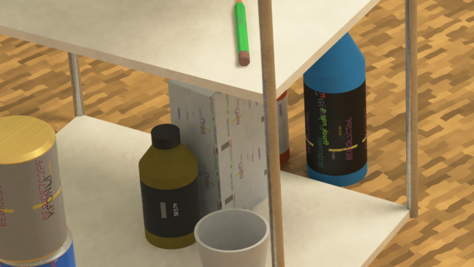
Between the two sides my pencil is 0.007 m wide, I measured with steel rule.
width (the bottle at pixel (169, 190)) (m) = 0.06
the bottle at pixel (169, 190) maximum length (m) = 0.14
